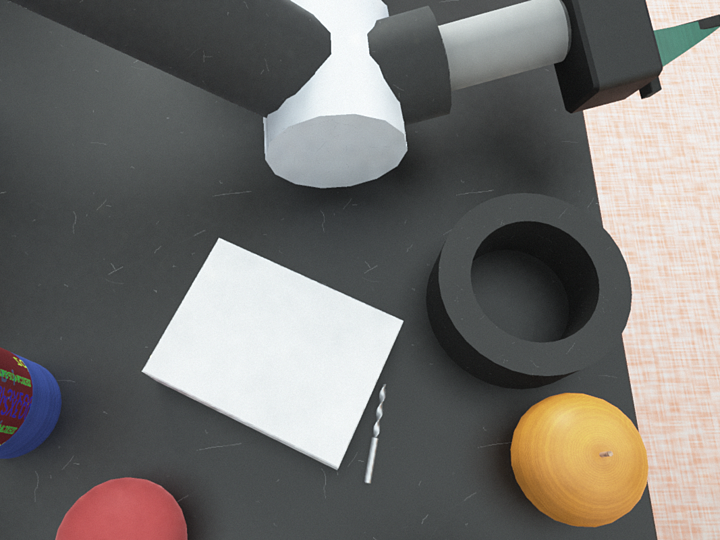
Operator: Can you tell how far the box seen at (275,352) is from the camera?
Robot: 14.1 inches.
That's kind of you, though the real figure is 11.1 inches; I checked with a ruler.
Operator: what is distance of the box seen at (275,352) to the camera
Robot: 11.1 inches.
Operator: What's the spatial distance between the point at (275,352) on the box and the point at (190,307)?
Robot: 1.8 inches.
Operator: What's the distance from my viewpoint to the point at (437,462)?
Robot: 11.6 inches.
